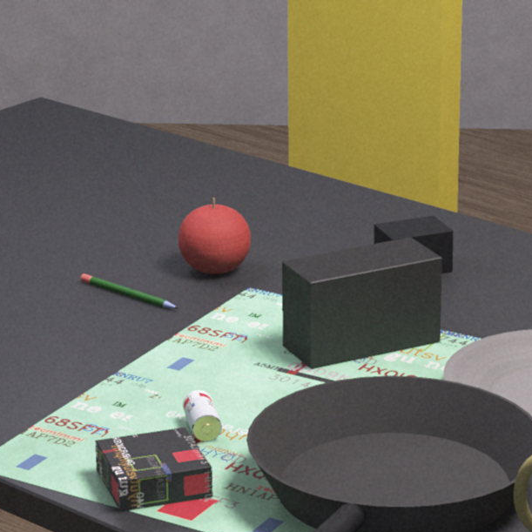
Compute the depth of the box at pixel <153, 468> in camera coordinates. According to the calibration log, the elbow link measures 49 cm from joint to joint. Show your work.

Physical size ~ 8.9 cm
Endpoints: (101, 477), (207, 460)
Size in pixels = sqrt((207 - 101)**2 + (477 - 460)**2) = 107 px
Focal length ~ 2350 px
Distance from the camera = focal length * physical size / size in pixels = 2350 * 8.9 / 107 = 195.5 cm
